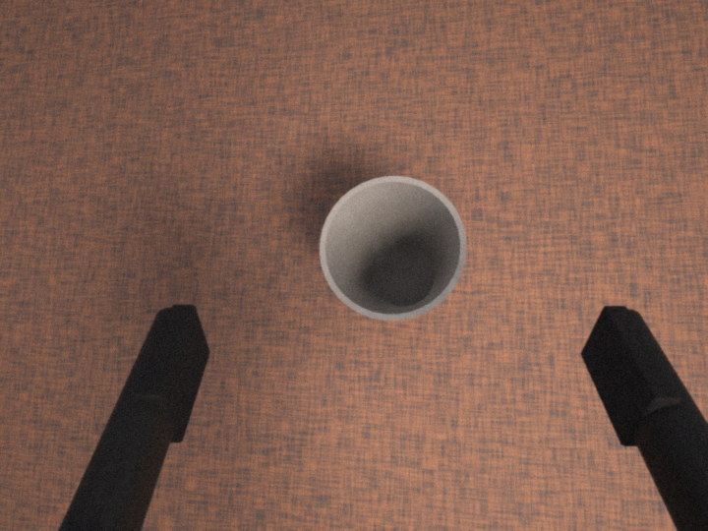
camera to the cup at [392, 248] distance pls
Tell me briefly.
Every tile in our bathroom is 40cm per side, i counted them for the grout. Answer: Somewhere near 33.2cm.
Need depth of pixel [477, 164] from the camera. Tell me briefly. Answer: The camera is 33.5cm from pixel [477, 164].
